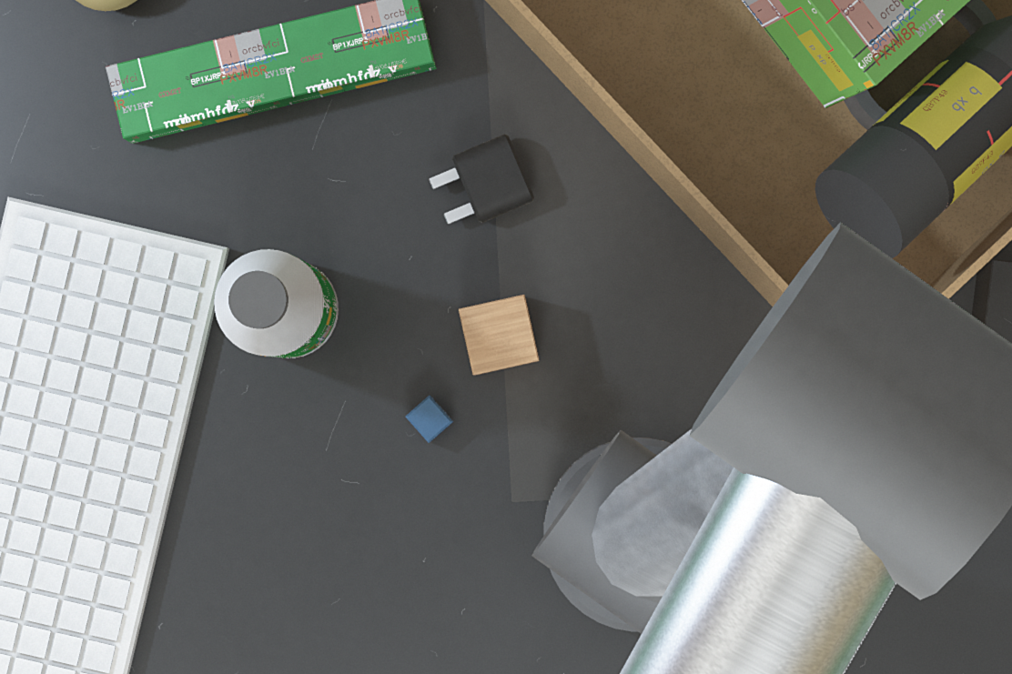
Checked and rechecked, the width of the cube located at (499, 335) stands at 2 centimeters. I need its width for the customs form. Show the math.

Physical size = 2.0 cm (your figure)
So the width is 2.0 cm.
